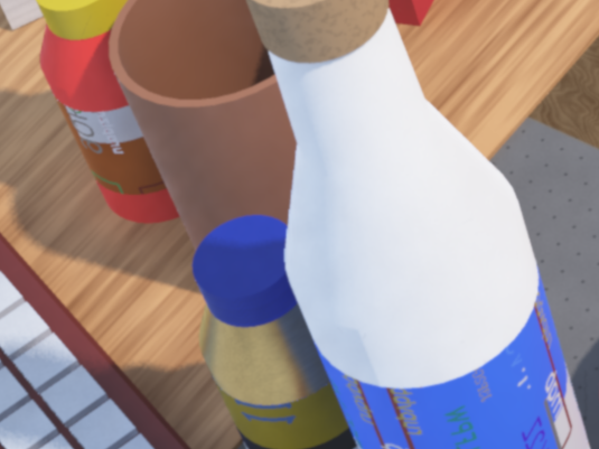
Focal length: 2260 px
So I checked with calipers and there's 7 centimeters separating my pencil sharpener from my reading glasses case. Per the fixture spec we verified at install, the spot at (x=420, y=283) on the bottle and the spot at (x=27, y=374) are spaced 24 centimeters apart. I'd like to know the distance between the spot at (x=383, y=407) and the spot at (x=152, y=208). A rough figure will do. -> 24 centimeters
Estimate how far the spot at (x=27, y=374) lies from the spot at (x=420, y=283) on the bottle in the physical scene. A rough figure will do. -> 24 centimeters
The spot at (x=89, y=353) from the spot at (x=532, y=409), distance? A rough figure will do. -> 21 centimeters
